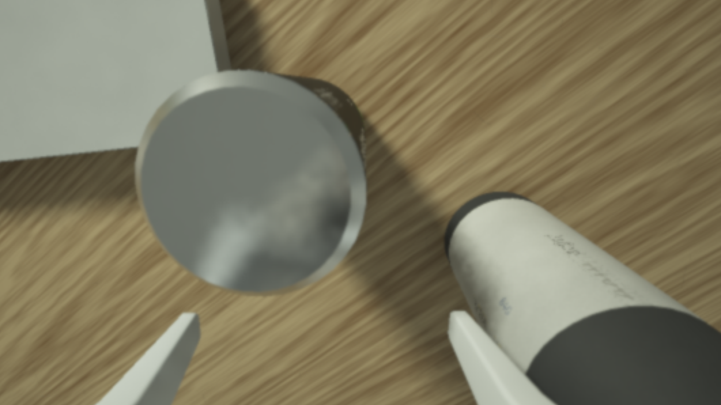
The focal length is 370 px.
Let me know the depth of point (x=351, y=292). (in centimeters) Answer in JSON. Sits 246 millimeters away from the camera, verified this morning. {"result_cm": 24.6}
